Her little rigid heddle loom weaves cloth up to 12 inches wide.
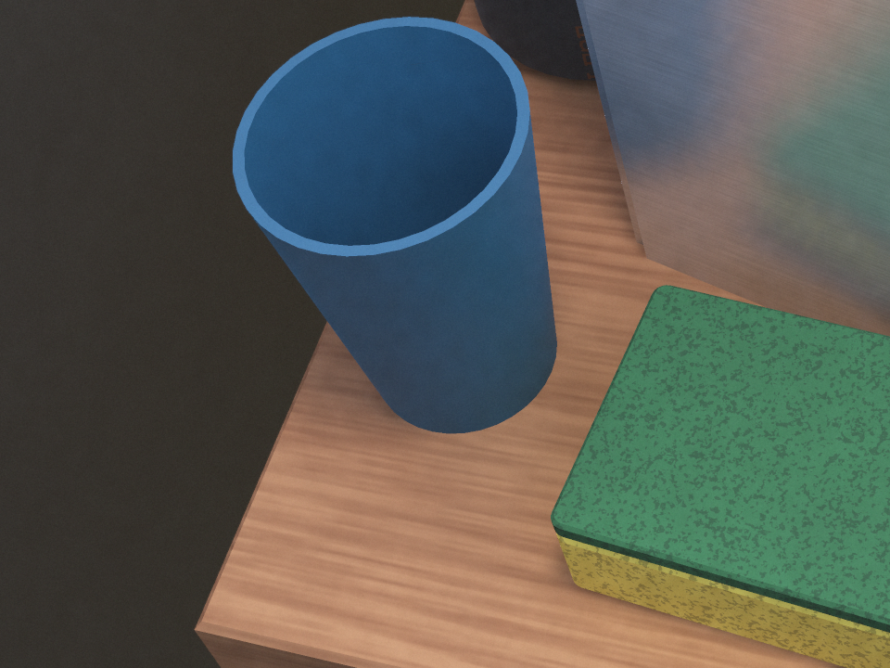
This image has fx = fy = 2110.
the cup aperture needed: 3 inches
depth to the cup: 22 inches
